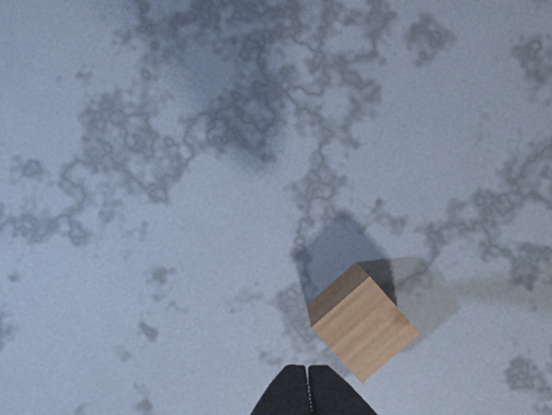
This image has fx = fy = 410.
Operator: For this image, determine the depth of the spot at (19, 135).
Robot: 0.23 meters
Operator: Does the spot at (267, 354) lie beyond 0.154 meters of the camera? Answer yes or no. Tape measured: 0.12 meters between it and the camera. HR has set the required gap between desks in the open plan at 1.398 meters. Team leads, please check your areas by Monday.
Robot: no
